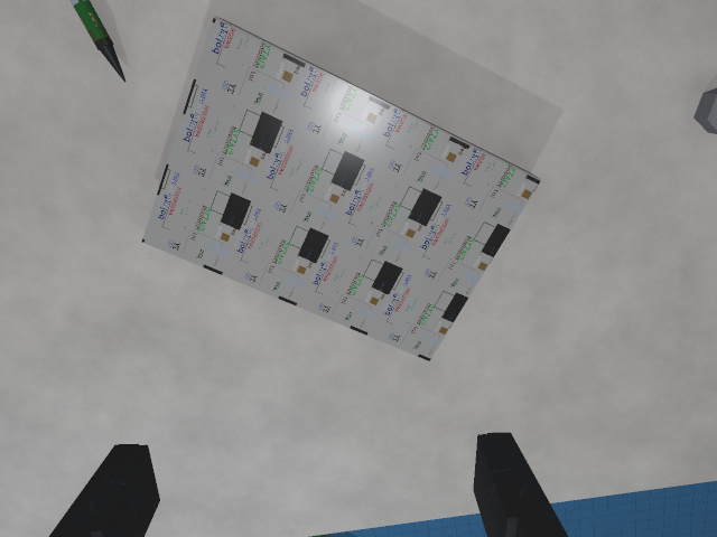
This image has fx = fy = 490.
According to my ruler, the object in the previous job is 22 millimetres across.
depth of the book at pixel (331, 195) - 309 millimetres.
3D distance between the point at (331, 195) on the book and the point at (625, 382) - 274 millimetres.
